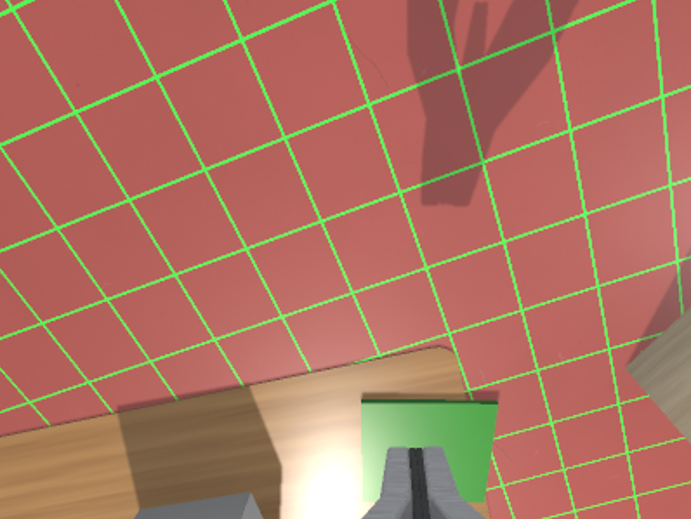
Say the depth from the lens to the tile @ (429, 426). 172 millimeters
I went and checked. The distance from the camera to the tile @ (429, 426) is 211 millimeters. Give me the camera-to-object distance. 211 millimeters
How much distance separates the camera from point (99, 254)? 200 millimeters
